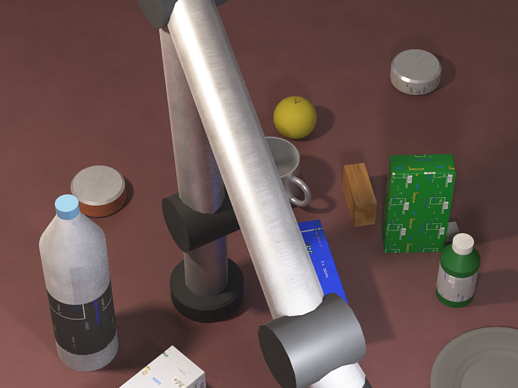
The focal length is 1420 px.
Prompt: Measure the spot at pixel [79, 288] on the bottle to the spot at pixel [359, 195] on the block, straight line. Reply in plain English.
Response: I get 1.7 feet.

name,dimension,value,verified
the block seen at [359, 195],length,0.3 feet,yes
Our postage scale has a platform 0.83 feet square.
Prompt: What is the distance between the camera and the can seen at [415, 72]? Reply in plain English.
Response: 7.3 feet.

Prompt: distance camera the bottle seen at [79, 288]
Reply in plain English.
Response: The depth is 5.7 feet.

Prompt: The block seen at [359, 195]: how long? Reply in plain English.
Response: Based on your figure, 0.3 feet.

